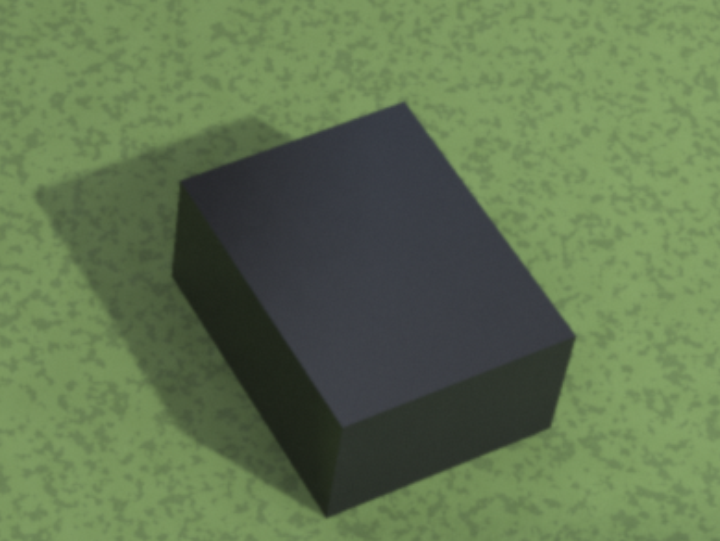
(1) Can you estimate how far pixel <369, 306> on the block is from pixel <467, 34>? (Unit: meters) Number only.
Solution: 0.084
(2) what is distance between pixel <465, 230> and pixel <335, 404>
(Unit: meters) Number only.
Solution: 0.039
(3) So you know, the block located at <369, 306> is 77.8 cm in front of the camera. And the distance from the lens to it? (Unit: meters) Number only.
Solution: 0.778
